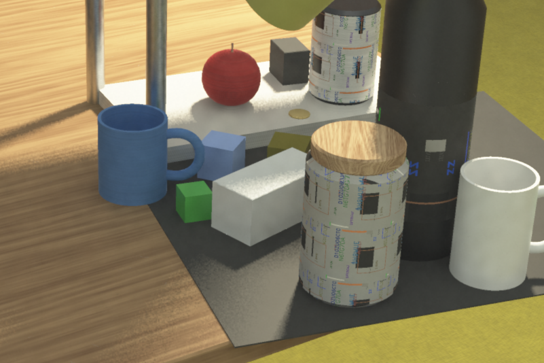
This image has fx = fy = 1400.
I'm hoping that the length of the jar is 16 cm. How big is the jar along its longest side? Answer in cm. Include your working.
Distance: about 119.2 cm
Opposite edges: (347, 307), (360, 121)
Span in pixels = sqrt((360 - 347)^2 + (307 - 121)^2) = 186 px
Actual span = distance * span in pixels / focal length = 119.2 * 186 / 1400 = 15.8 cm
